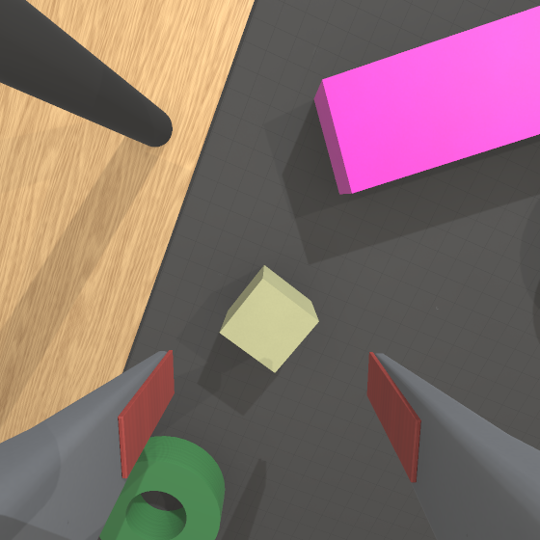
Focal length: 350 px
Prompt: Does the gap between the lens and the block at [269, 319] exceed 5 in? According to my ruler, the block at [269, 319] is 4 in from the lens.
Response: No

